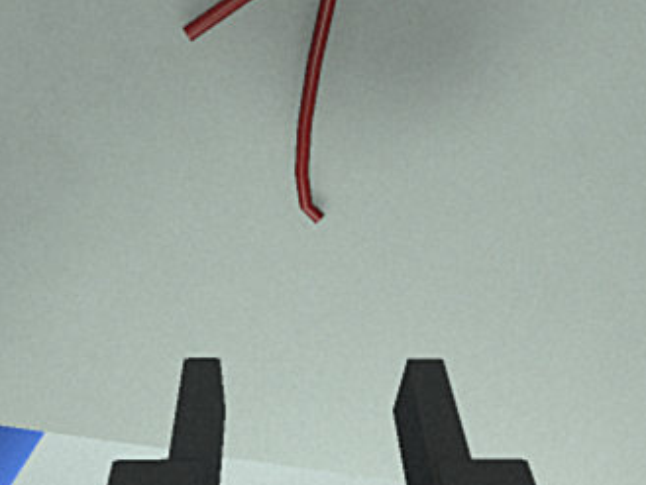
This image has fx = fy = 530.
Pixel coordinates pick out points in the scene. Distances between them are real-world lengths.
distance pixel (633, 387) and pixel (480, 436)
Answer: Approx. 83 mm.
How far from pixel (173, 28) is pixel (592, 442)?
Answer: Approx. 305 mm.
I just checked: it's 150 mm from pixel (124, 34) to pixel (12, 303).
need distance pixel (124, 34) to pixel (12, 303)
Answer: 150 mm.
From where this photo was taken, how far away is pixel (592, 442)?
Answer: Approx. 313 mm.
